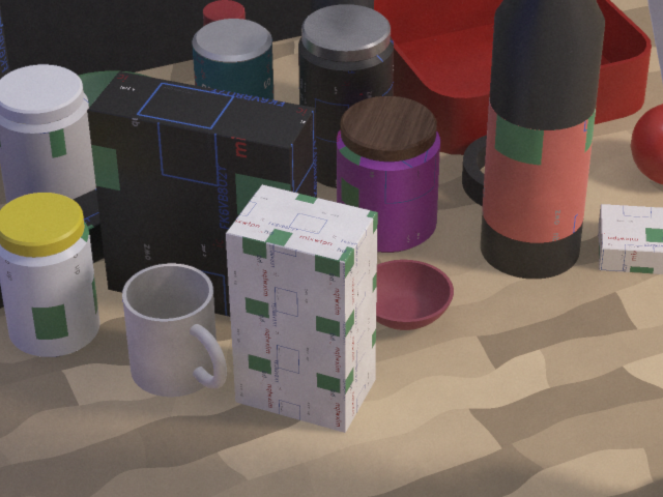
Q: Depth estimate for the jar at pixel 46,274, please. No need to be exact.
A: ~4 ft
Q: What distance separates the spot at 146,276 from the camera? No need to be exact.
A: ~4 ft
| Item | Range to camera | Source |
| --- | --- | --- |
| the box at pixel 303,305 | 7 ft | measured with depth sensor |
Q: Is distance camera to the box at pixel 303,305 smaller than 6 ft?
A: no
